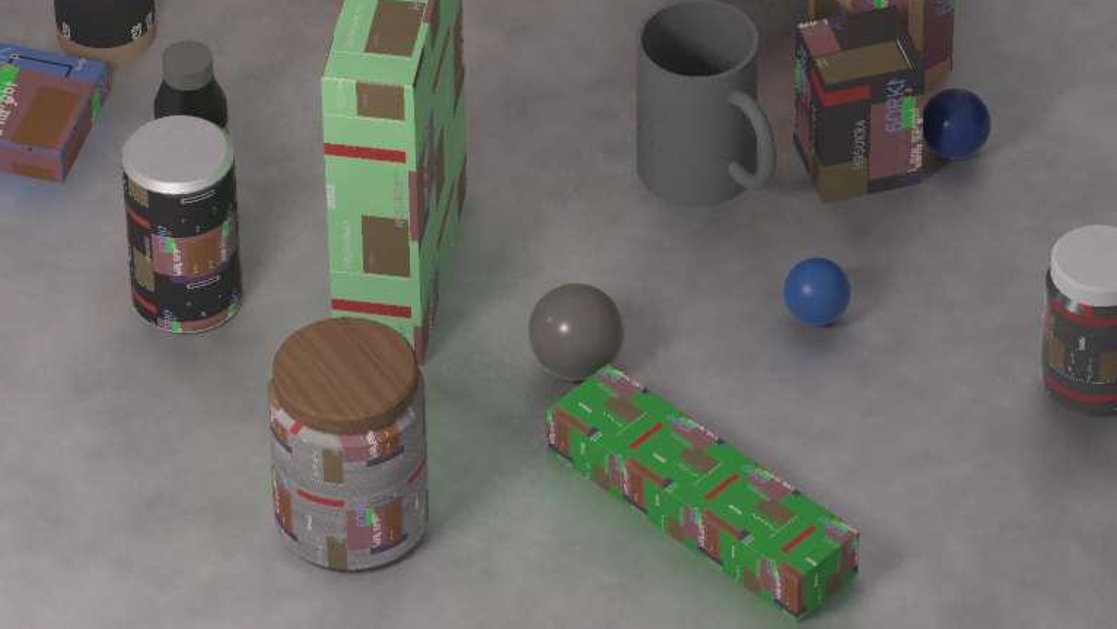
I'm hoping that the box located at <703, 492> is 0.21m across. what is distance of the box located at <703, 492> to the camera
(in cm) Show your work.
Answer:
True size ≈ 6.2 cm
Opposite edges: (671, 537), (732, 446)
Size in pixels = √((732 - 671)² + (537 - 446)²) = 110 px
Focal length ≈ 6310 px
Depth = focal length · true size / size in pixels = 6310 · 6.2 / 110 = 355.7 cm
